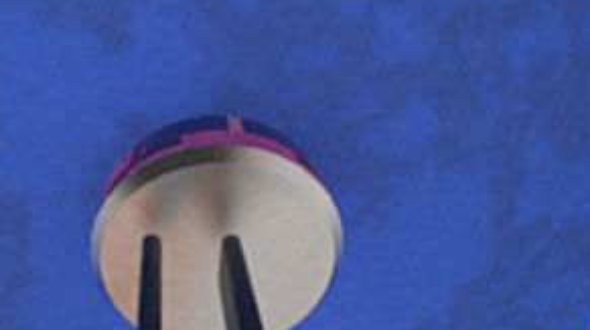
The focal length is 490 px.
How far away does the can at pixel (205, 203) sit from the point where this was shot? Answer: about 144 mm
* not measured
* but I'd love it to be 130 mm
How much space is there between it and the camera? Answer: about 144 mm
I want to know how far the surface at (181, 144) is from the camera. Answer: about 143 mm
